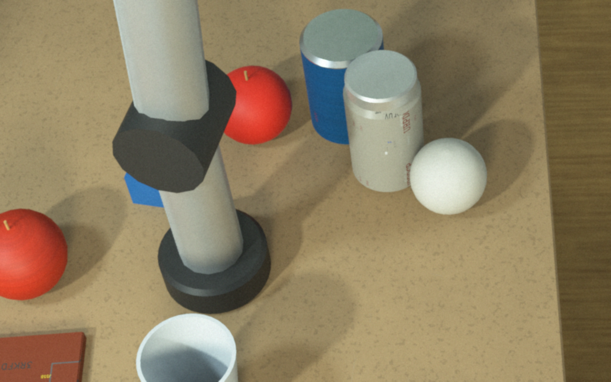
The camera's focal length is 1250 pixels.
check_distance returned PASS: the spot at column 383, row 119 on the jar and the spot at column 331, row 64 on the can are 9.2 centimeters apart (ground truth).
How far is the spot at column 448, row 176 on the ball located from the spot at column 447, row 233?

About 7.3 centimeters

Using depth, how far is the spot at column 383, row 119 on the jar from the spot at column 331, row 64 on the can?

9.2 centimeters

